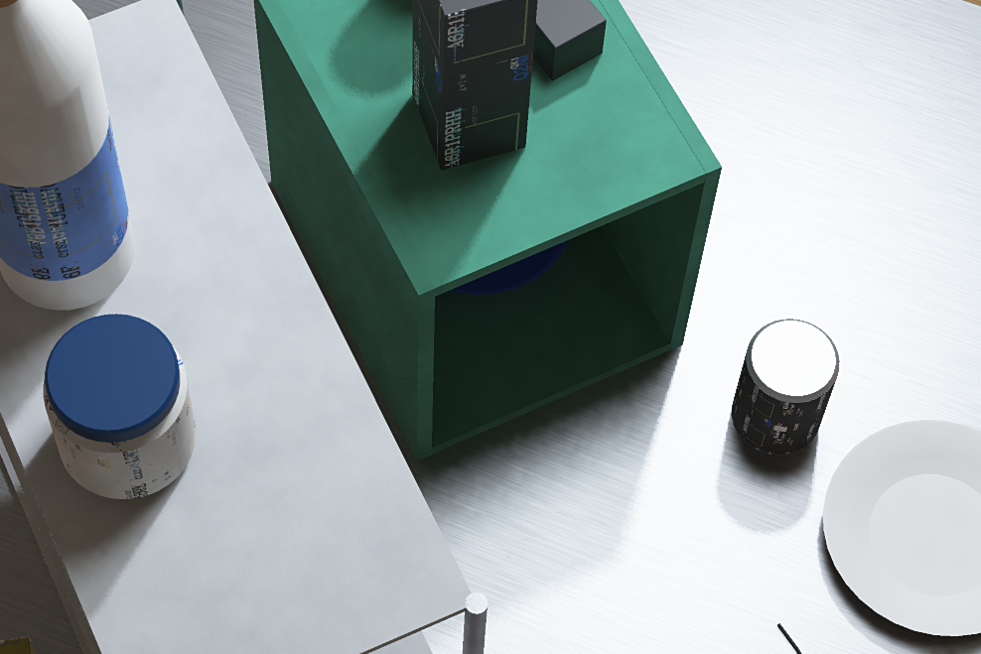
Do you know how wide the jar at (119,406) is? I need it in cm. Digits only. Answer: 8
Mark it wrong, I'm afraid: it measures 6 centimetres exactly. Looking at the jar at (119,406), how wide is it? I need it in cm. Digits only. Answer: 6
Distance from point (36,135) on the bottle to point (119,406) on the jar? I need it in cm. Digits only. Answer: 12
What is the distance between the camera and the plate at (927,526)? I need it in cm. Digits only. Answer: 145
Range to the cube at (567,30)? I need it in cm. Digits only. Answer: 132
